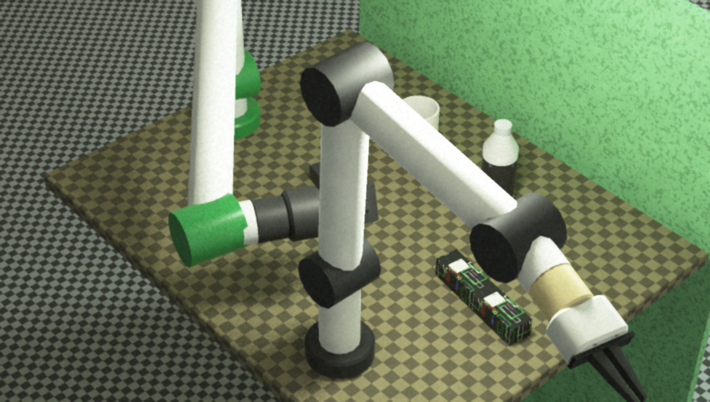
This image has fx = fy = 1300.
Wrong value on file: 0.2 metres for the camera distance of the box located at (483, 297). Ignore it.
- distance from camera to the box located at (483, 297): 2.1 metres
